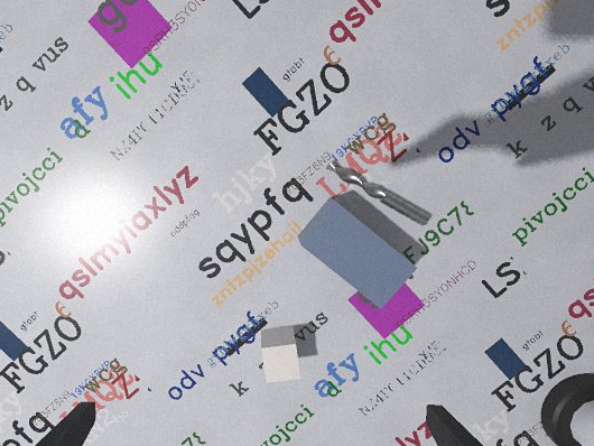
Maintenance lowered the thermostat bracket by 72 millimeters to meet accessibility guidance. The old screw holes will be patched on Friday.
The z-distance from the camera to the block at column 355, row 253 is 390 millimeters.
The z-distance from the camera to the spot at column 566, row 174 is 439 millimeters.
